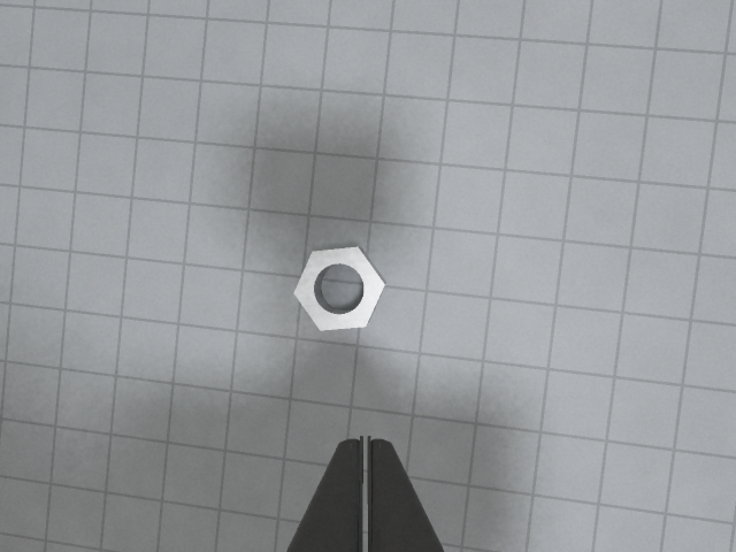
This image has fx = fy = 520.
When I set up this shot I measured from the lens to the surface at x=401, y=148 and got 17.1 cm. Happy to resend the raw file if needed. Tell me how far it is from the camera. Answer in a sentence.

The depth is 17.1 cm.

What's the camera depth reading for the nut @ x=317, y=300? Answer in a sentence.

The depth is 16.3 cm.

